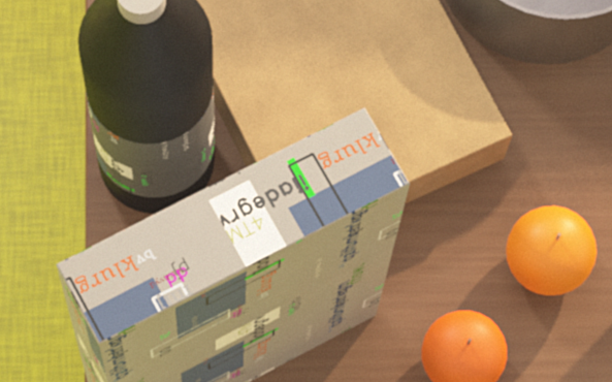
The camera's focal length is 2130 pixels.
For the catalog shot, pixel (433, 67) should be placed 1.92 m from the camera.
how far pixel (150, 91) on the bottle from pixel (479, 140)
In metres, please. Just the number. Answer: 0.3
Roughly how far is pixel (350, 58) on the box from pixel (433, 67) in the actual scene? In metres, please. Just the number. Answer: 0.06
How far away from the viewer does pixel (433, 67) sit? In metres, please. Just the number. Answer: 1.59
